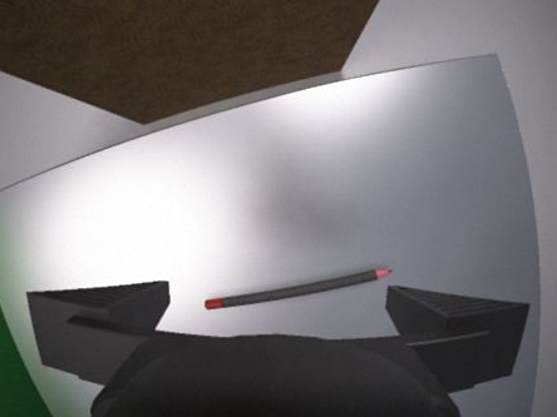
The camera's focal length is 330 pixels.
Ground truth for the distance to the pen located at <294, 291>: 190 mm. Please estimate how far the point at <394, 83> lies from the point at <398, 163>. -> 50 mm.
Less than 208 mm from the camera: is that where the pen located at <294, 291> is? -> Yep.
